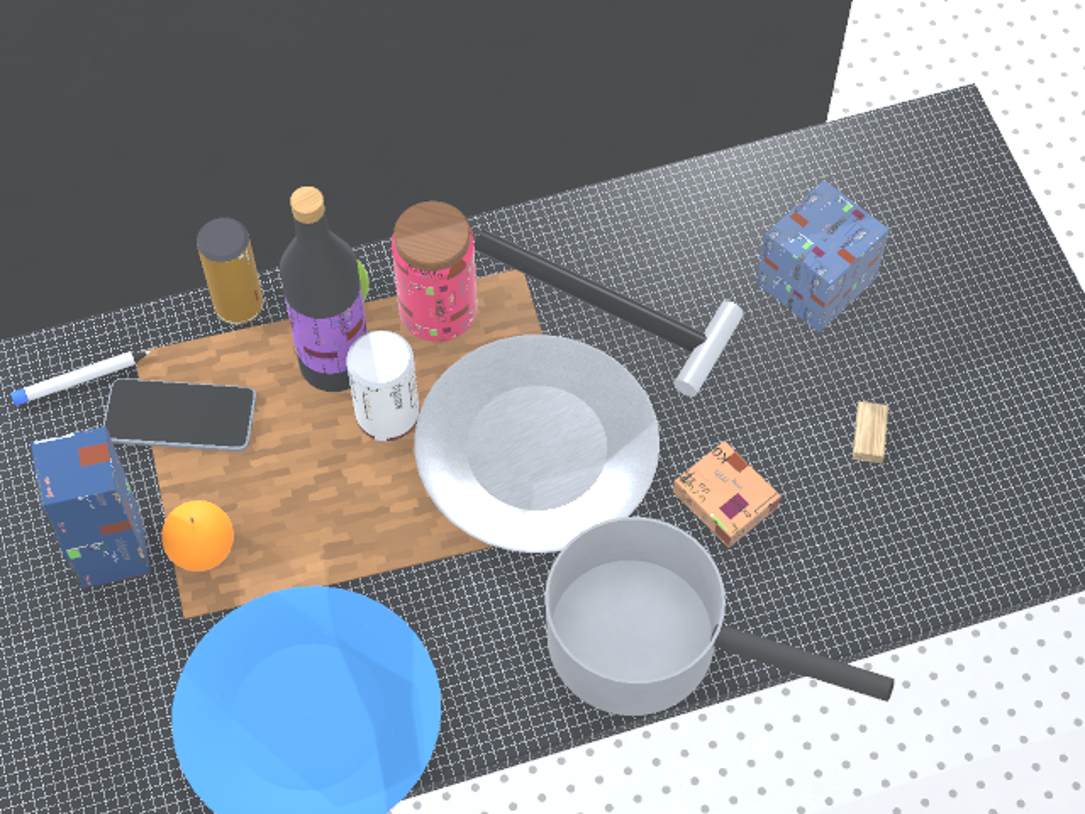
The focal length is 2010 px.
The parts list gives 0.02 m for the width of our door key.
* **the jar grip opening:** 0.08 m.
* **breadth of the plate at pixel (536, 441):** 0.25 m.
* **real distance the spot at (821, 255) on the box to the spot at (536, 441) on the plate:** 0.35 m.
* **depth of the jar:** 2.01 m.
